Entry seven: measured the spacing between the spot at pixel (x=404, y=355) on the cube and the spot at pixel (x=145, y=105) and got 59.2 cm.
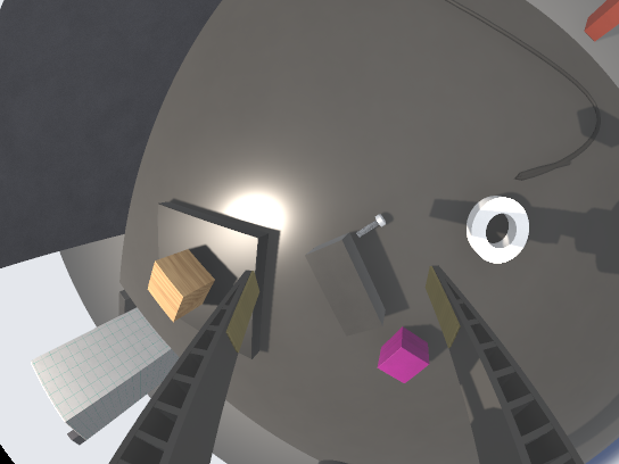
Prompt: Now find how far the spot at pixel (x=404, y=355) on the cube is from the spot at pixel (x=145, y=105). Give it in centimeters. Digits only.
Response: 59.2

